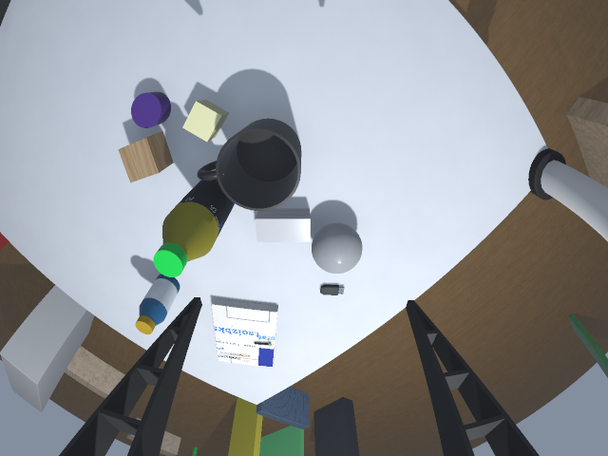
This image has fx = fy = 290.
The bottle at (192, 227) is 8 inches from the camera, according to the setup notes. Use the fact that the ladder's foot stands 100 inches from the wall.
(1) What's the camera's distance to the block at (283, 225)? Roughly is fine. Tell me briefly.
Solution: 12 inches from the camera.
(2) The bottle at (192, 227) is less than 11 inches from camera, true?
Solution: Yes.
